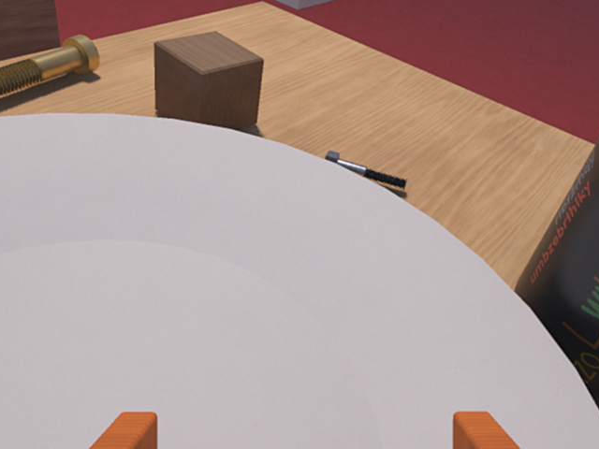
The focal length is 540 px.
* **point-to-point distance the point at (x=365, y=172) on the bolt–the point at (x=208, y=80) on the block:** 3.1 inches
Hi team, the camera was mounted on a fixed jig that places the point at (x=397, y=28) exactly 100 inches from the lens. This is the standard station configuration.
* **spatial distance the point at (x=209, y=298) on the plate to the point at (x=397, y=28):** 102.1 inches
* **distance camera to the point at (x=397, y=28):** 100 inches
